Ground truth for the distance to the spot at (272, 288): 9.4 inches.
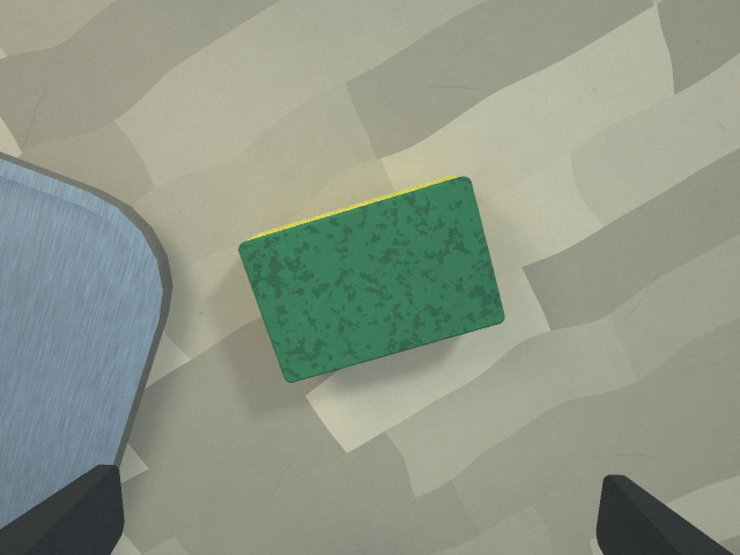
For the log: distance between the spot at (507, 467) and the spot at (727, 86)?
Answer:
I get 9.6 inches.
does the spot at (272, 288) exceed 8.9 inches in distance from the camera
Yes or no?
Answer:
Yes.
